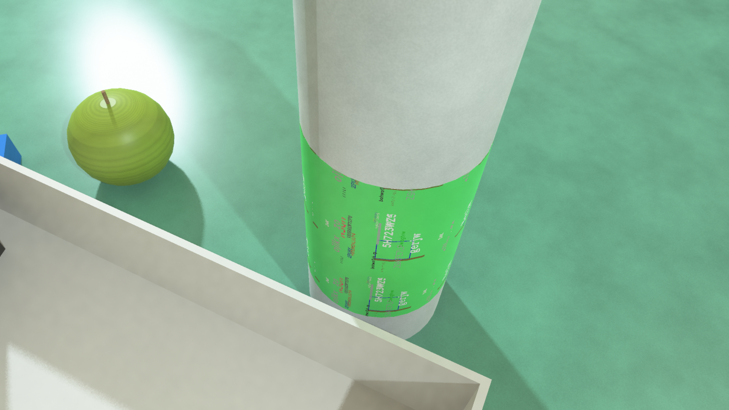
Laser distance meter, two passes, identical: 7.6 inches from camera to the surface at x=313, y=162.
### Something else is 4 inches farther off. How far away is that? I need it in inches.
11.6 inches

